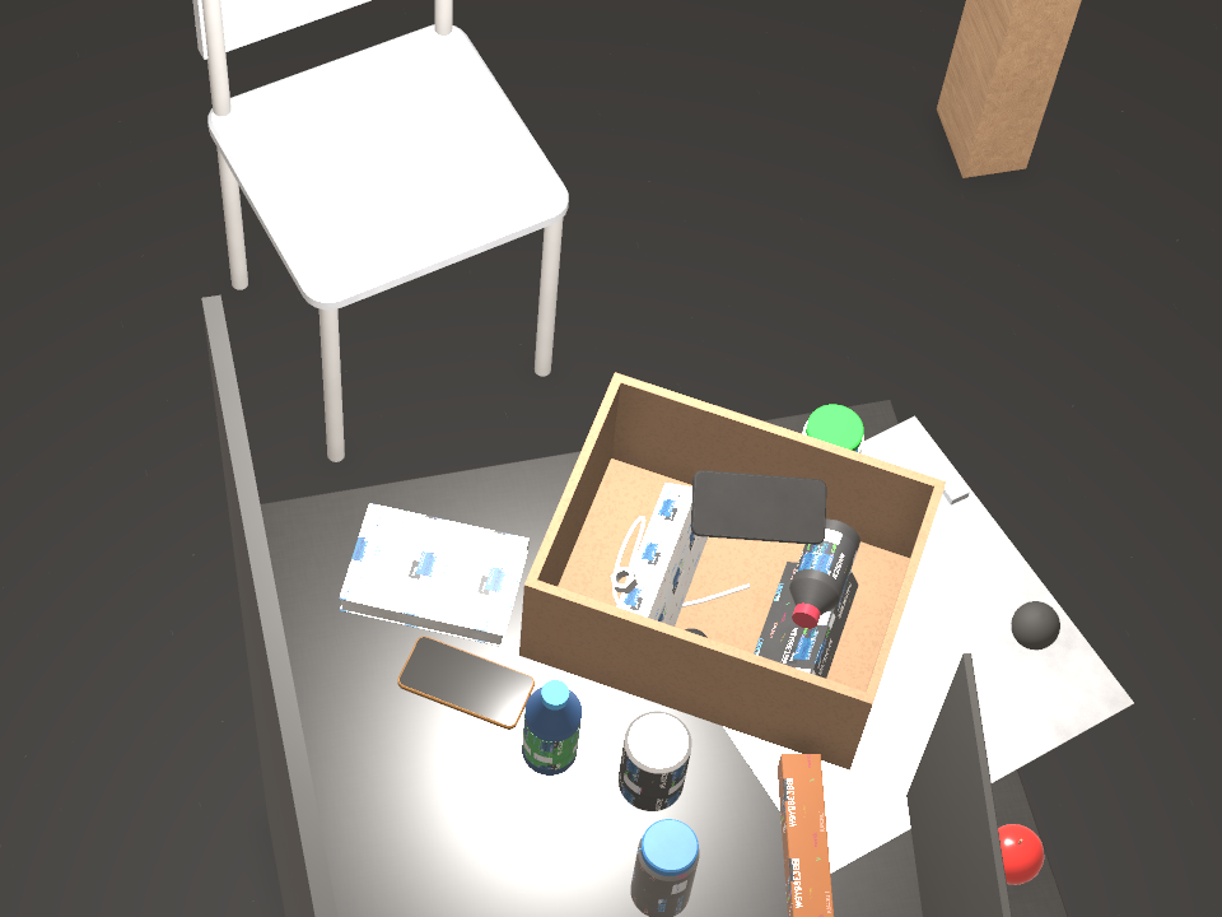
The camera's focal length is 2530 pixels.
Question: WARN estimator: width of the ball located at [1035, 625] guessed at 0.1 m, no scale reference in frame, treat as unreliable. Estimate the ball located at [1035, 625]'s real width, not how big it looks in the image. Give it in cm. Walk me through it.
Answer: Depth ~ 292.0 cm
Opposite edges: (1011, 625), (1059, 625)
Size in the image = 1059 - 1011 = 48 px
Real size = depth * size in the image / focal length = 292.0 * 48 / 2530 = 5.5 cm
